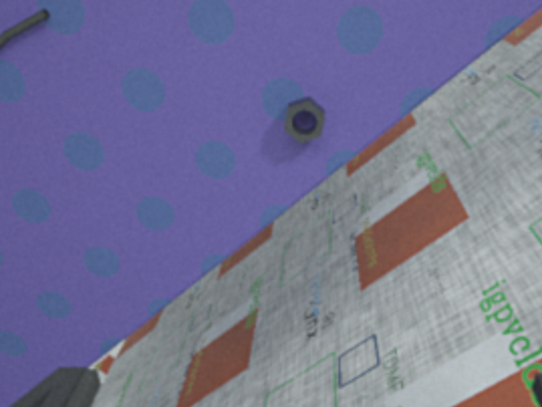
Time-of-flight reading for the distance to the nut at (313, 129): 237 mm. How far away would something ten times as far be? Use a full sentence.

That comes to 2370 mm.

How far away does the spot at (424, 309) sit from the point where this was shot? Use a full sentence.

The camera sees the spot at (424, 309) at a depth of 516 mm.

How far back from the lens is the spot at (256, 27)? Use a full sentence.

The range from the camera to the spot at (256, 27) is 226 mm.

